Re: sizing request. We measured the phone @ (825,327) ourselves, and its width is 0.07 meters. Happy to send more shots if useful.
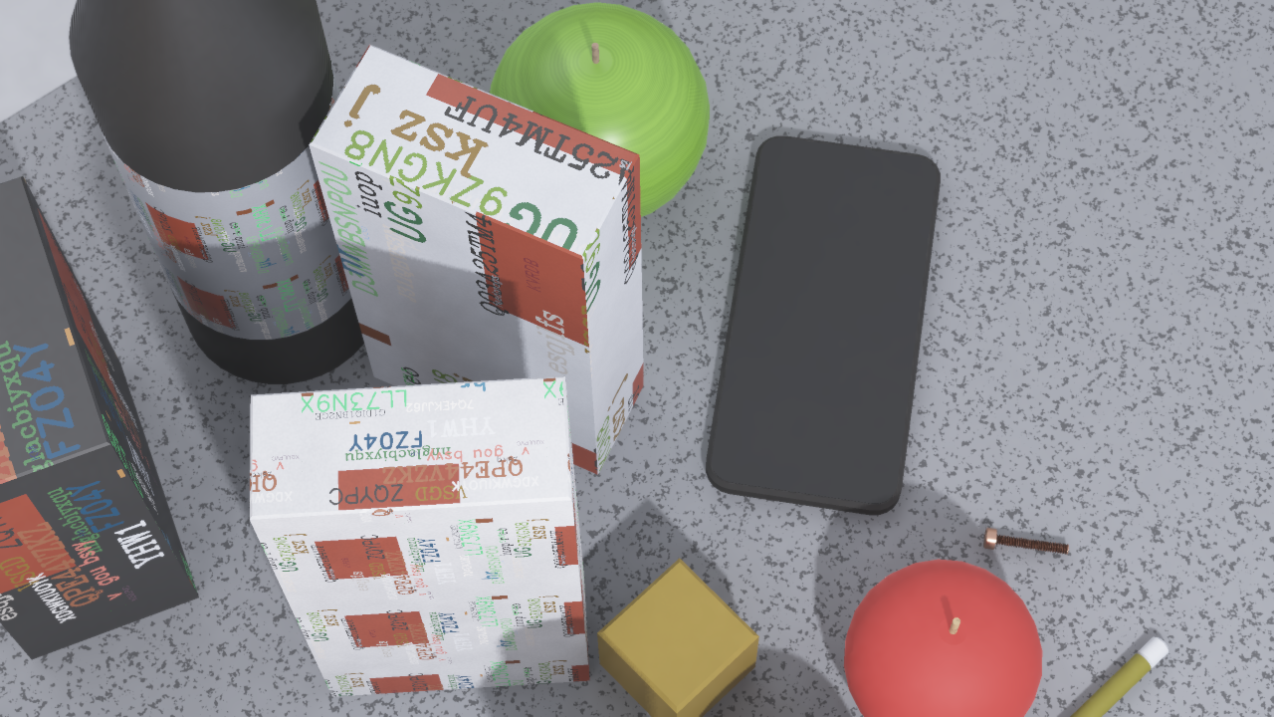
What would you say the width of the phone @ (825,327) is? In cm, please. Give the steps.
True span ≈ 7.0 cm, as given
No estimate is needed, so the answer is 7.0 cm.
